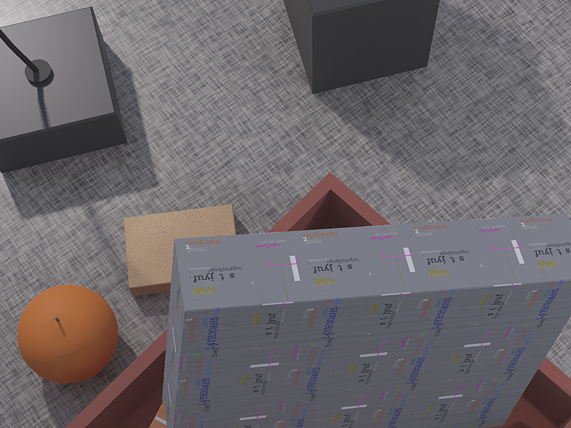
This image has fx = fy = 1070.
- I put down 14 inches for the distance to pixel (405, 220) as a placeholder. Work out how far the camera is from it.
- 39.2 inches
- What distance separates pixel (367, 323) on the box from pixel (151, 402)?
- 12.1 inches
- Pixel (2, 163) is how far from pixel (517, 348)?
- 20.3 inches
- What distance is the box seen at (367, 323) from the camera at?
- 27.4 inches
